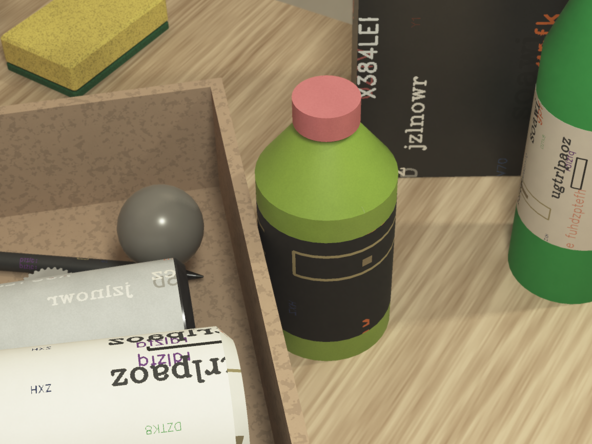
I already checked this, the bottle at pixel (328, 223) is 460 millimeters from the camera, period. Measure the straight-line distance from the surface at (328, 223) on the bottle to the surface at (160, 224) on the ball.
84 millimeters
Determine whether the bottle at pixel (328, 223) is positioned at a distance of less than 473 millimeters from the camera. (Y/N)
Y
